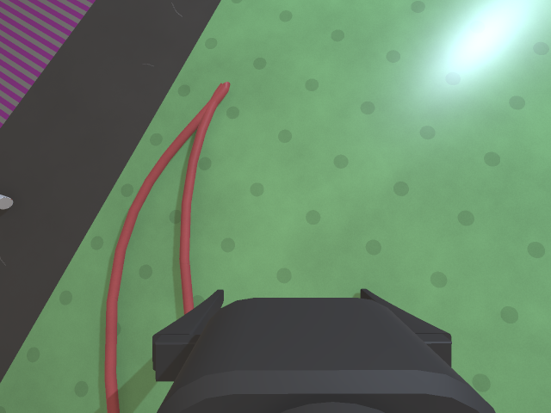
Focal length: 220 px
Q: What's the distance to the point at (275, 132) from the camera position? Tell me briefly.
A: I'd estimate 172 millimetres.
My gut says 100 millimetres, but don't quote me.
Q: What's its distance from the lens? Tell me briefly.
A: It's 172 millimetres away.
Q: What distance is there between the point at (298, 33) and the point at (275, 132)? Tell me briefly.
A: Roughly 87 millimetres.
